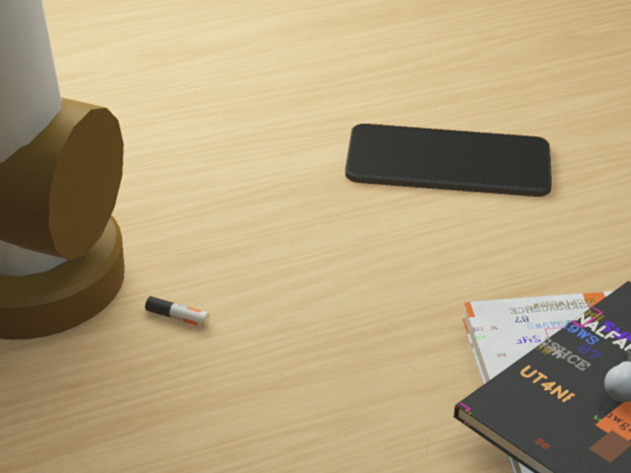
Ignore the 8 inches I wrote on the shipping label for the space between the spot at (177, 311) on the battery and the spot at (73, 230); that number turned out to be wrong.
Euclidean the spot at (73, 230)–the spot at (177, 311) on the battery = 4 inches
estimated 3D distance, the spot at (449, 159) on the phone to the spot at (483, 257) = 5 inches
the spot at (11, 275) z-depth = 36 inches
